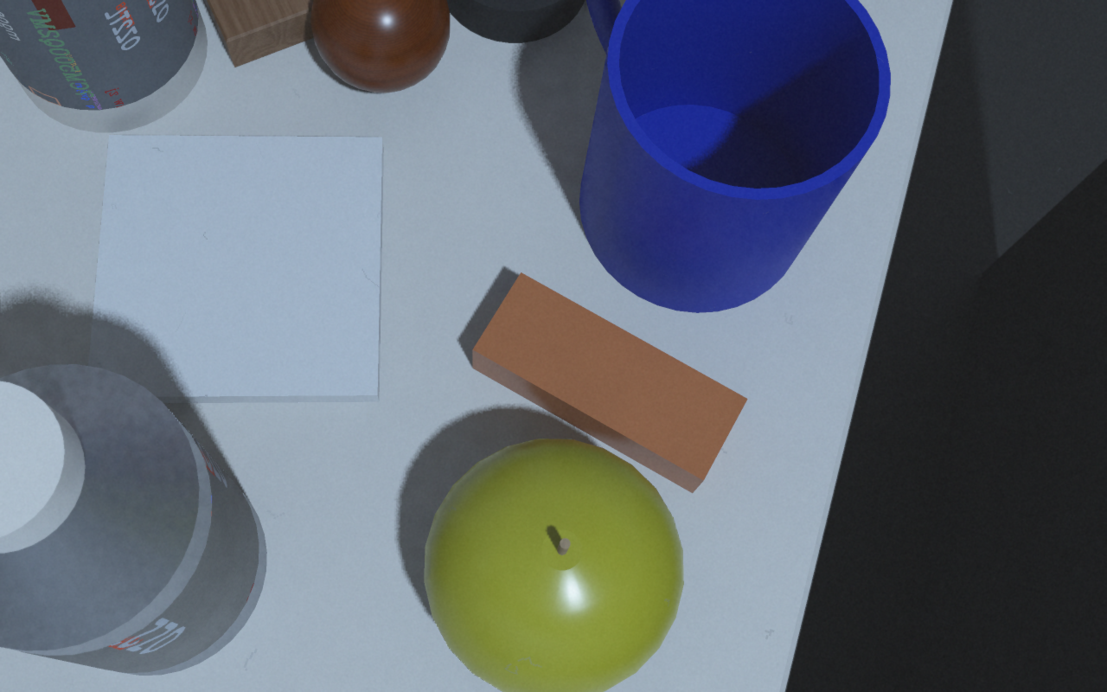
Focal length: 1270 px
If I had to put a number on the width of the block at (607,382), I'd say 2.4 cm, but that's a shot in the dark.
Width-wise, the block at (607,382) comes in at 3.2 cm.
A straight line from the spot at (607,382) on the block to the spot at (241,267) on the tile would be 11.5 cm long.
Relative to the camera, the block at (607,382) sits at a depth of 36.4 cm.
